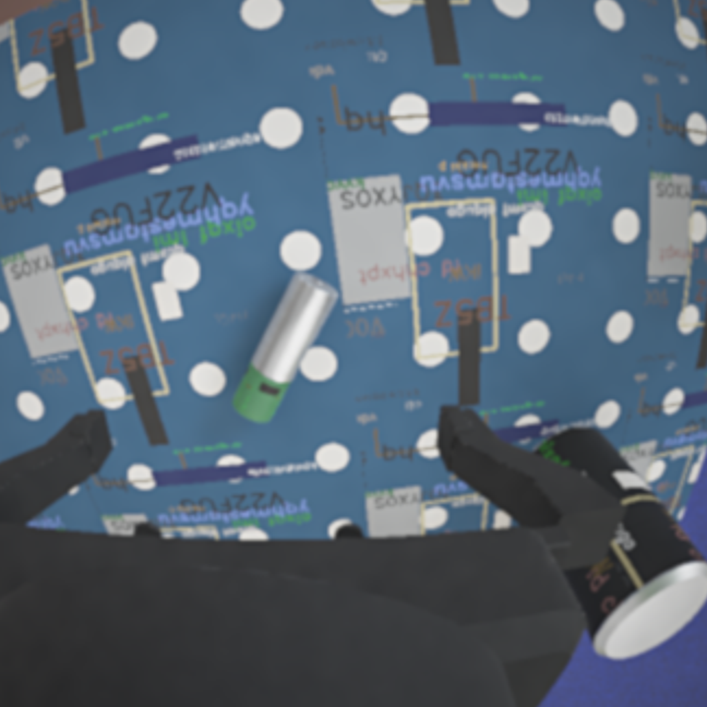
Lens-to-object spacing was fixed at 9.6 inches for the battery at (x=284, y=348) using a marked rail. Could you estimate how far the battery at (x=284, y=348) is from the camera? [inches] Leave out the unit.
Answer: 9.6
